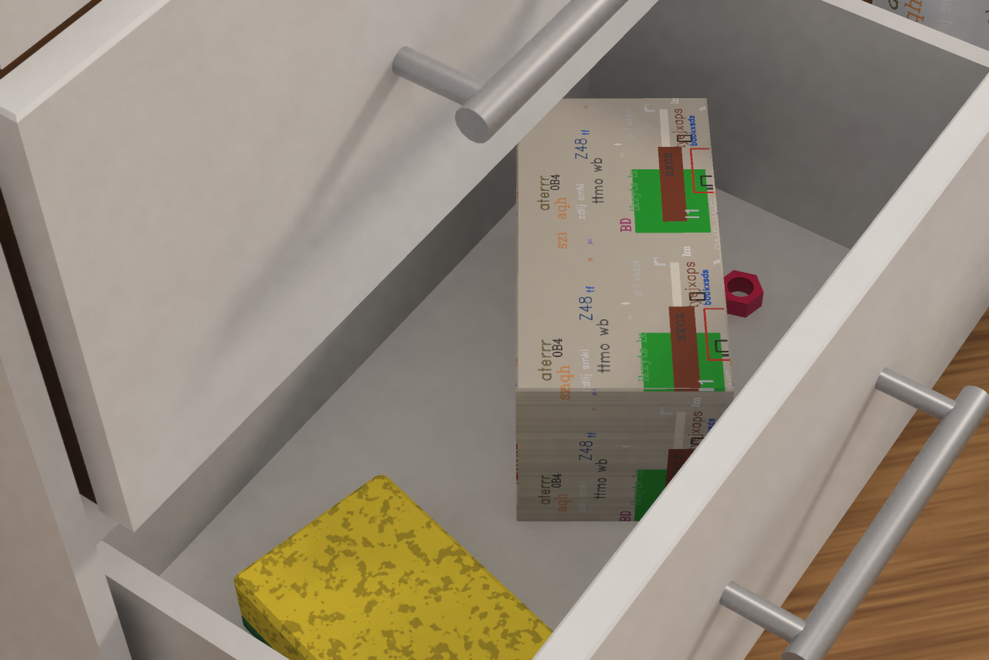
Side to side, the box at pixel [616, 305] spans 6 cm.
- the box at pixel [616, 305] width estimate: 6 cm
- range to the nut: 62 cm
